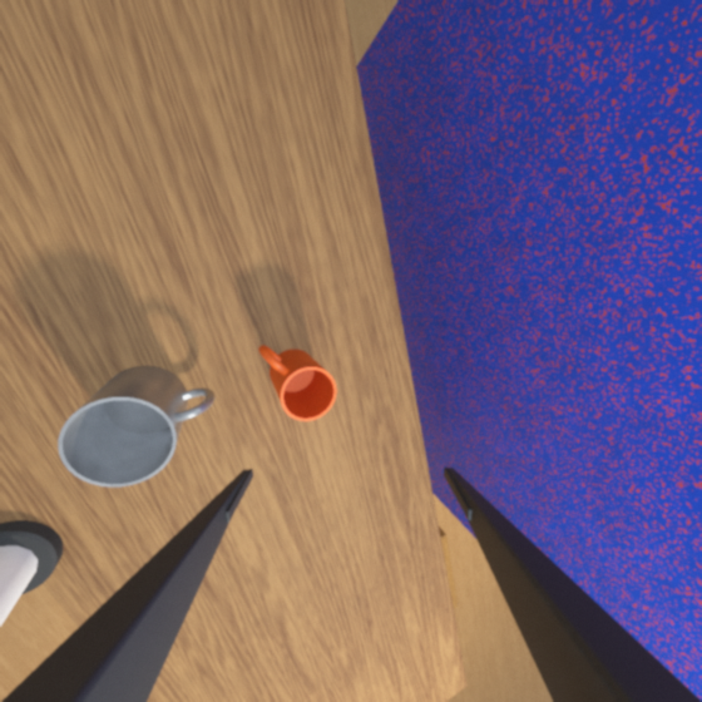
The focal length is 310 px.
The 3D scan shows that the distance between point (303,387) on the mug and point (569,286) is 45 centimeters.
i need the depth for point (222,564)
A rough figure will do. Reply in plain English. 43 centimeters.
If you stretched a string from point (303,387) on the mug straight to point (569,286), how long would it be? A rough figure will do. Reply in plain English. It comes to 45 centimeters.
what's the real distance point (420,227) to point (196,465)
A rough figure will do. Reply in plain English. 72 centimeters
